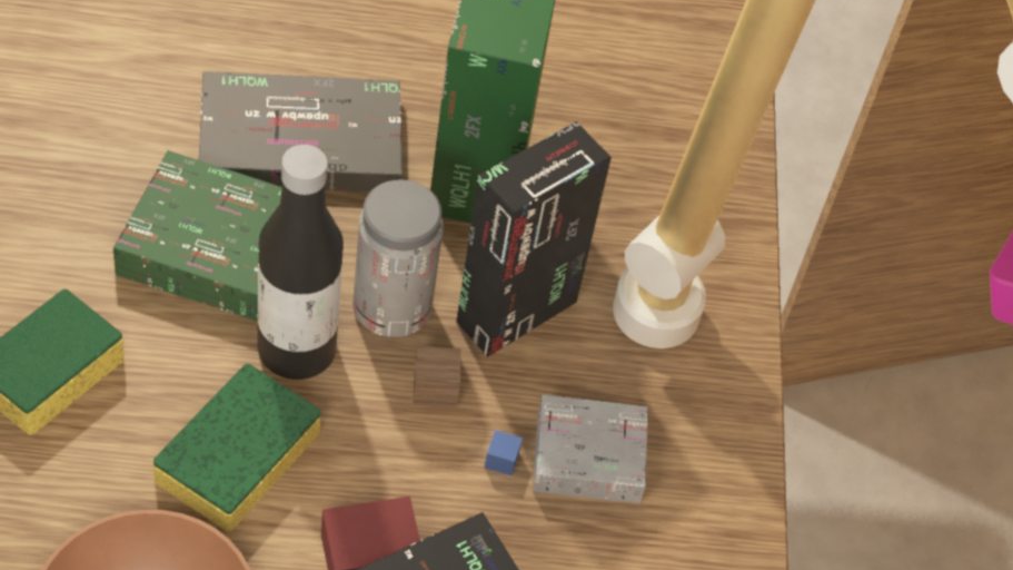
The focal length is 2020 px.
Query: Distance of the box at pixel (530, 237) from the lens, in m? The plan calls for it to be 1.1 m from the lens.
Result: 1.48
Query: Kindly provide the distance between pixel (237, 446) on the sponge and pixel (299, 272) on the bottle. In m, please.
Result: 0.14
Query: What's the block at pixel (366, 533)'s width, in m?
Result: 0.04
